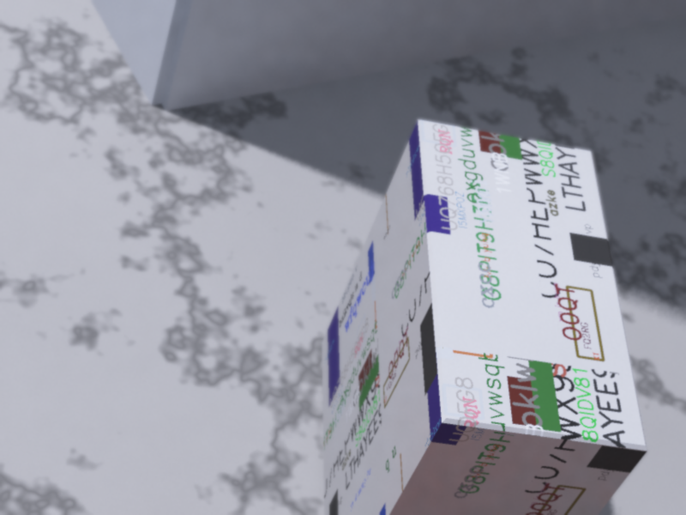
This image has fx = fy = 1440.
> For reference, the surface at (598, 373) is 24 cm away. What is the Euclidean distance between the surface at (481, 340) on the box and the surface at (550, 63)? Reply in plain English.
Straight-line distance, the surface at (481, 340) on the box to the surface at (550, 63): 18.8 cm.
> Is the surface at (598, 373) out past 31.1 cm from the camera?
no
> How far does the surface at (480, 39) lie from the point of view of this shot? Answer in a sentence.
The surface at (480, 39) sits 39.8 cm from the camera.
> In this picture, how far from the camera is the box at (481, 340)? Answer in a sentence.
The distance from the camera to the box at (481, 340) is 23.8 cm.
